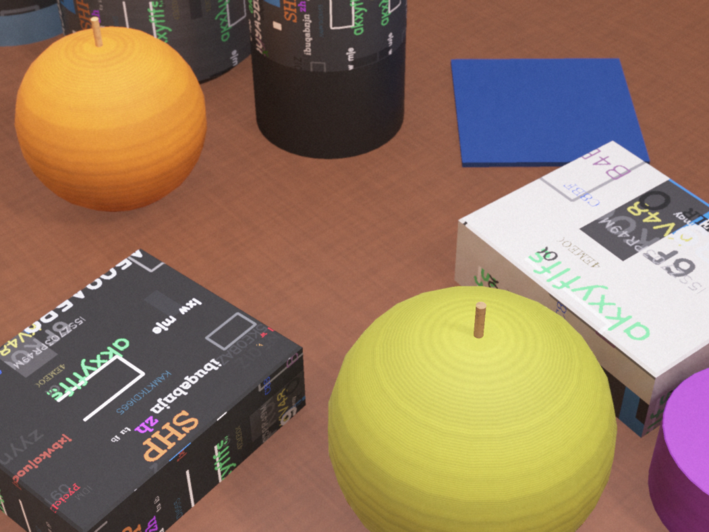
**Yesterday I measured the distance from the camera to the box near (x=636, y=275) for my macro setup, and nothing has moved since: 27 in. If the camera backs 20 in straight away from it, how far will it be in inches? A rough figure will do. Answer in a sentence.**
That comes to 47 in.

